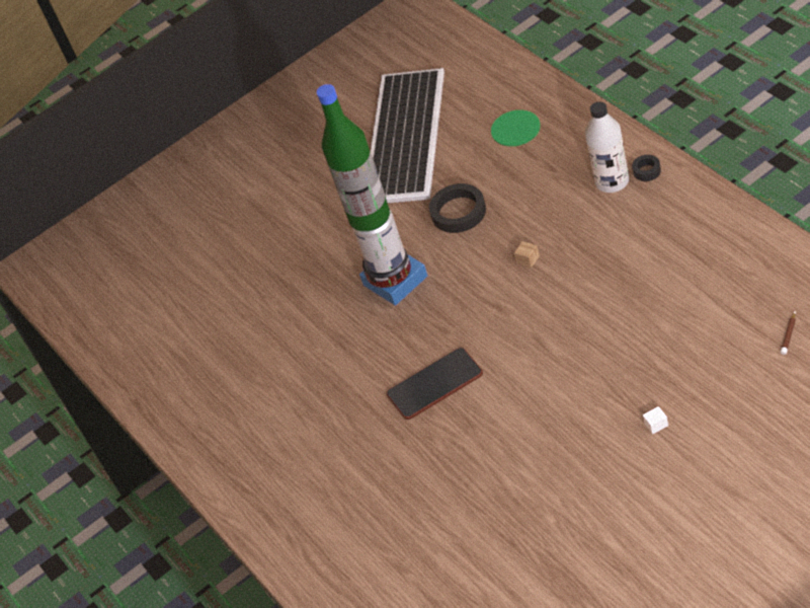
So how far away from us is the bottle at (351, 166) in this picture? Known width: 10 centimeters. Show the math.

True size = 10.0 cm (given)
Opposite edges: (328, 164), (368, 150)
Size in the image = sqrt((368 - 328)**2 + (164 - 150)**2) = 42 px
Focal length ~ 1670 px
Distance from the camera = focal length * true size / size in the image = 1670 * 10.0 / 42 = 397.6 cm
